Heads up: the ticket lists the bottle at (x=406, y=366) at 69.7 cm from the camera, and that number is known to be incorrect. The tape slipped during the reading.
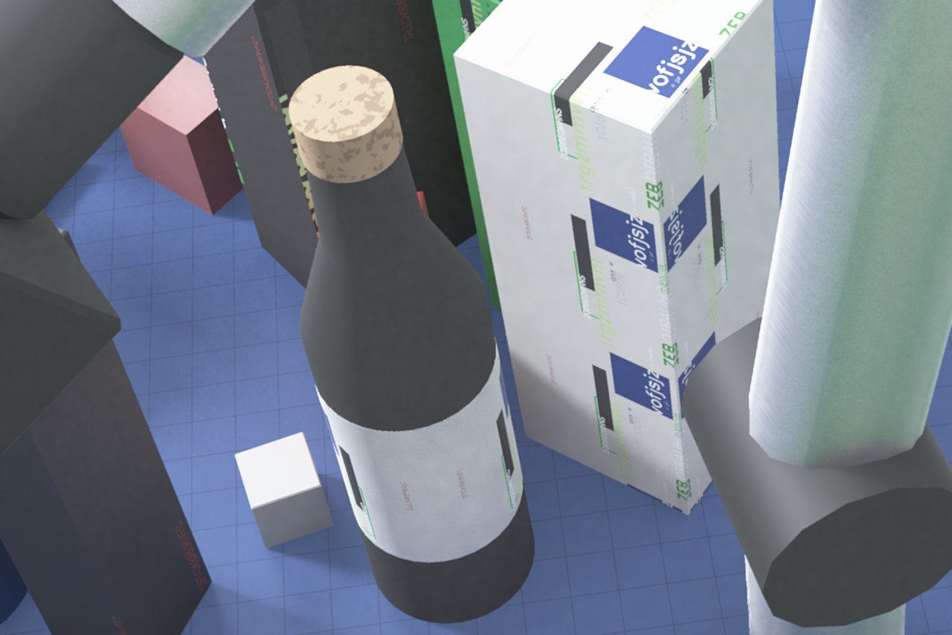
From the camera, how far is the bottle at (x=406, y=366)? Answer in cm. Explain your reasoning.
Real size ≈ 5.8 cm
Edge pixels: (308, 363), (491, 325)
Size in pixels = √((491 - 308)² + (363 - 325)²) = 187 px
Focal length ≈ 2180 px
Distance = focal length × real size / size in pixels = 2180 × 5.8 / 187 = 67.6 cm
